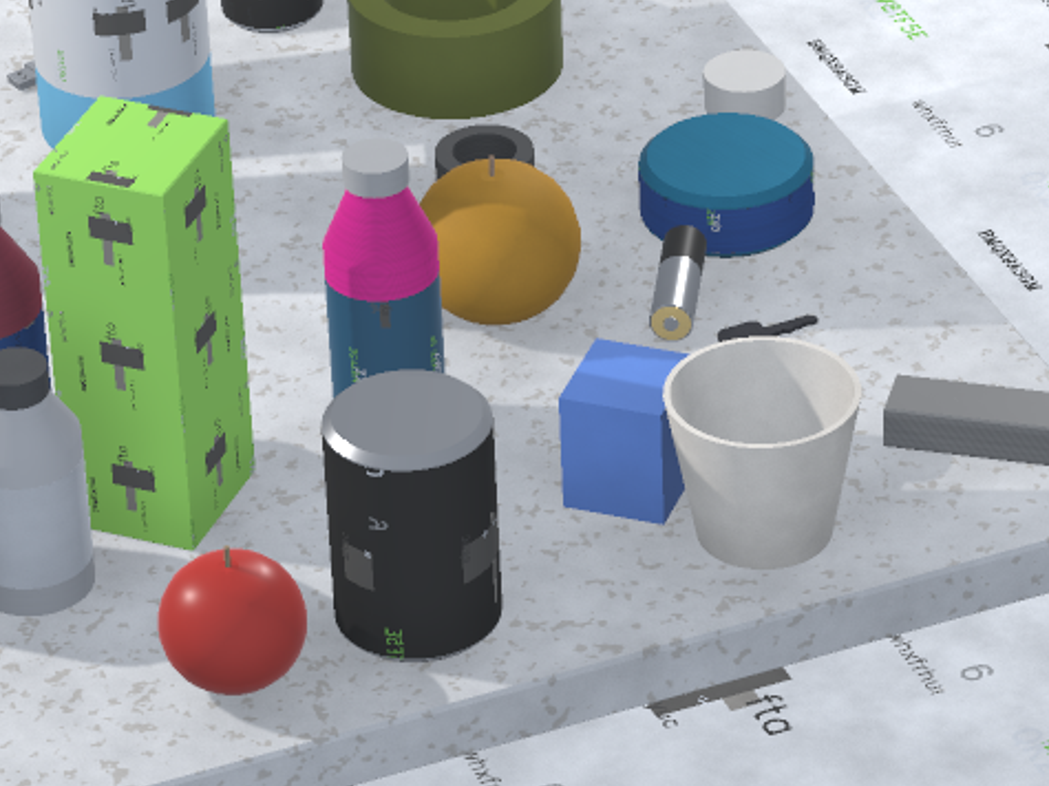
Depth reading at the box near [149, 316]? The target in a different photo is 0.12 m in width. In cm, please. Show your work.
True size ~ 8.9 cm
Endpoints: (50, 331), (241, 316)
Size in the image = sqrt((241 - 50)**2 + (331 - 316)**2) = 192 px
Focal length ~ 5690 px
Distance from the camera = focal length * true size / size in the image = 5690 * 8.9 / 192 = 263.8 cm
